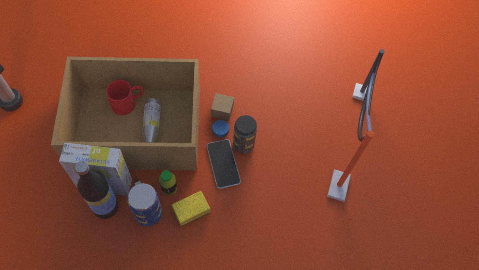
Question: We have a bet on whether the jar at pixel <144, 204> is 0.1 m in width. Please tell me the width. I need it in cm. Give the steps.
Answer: Distance from the camera ≈ 133.5 cm
Endpoints: (131, 209), (158, 200)
Span in the image = sqrt((158 - 131)^2 + (209 - 200)^2) = 28 px
Focal length ≈ 490 px
Physical span = distance from the camera * span in the image / focal length = 133.5 * 28 / 490 = 7.6 cm
